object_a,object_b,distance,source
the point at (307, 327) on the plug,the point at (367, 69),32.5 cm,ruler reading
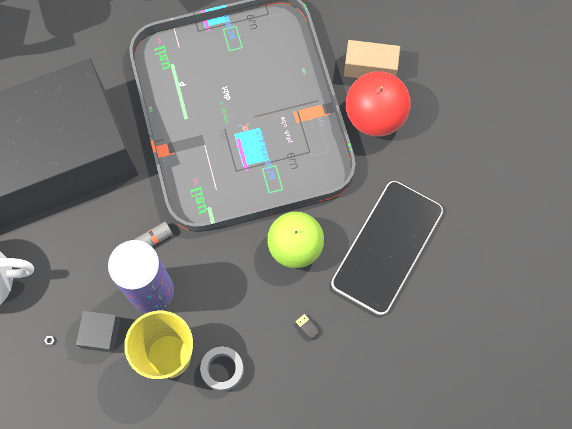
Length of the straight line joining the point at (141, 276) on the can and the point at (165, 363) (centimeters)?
14.7
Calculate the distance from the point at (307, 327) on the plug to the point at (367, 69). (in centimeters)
32.5
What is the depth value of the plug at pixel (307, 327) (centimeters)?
102.9
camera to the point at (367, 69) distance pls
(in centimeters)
110.6
